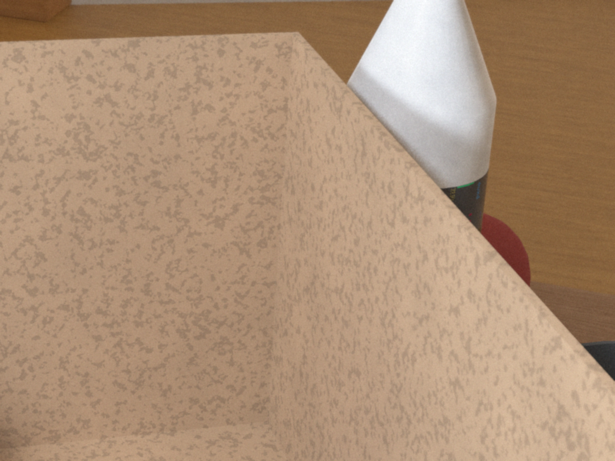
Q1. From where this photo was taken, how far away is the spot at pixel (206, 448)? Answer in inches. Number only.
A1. 35.3

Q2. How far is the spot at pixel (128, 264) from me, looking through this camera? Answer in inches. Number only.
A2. 33.8

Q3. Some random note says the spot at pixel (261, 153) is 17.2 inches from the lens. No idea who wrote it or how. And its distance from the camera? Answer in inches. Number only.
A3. 33.7

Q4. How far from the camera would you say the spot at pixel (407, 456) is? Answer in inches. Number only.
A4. 28.2

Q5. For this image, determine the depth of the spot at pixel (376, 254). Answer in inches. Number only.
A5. 29

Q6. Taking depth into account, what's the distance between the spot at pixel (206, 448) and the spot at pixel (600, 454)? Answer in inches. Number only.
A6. 15

